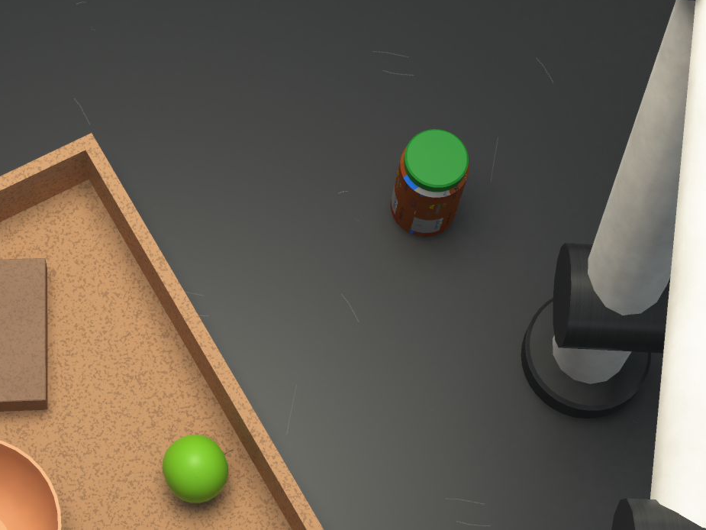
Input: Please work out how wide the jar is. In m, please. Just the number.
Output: 0.07
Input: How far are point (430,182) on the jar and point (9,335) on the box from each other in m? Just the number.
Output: 0.44
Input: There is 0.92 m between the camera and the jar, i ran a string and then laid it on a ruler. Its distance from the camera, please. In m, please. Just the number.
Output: 0.92
